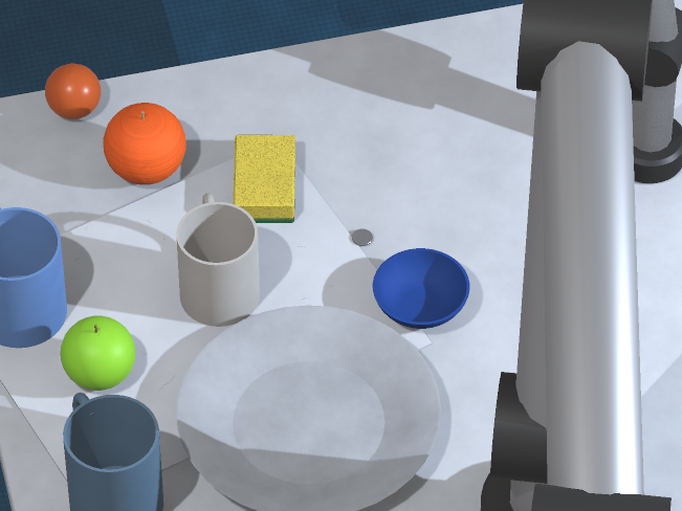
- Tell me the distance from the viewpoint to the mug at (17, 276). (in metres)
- 3.97 m
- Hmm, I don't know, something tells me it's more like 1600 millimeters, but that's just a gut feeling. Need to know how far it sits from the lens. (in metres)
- 3.97 m
